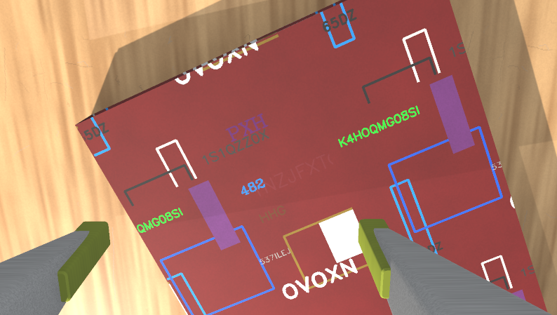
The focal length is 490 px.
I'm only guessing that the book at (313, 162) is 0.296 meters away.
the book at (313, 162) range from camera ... 0.217 meters
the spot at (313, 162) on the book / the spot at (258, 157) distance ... 0.025 meters
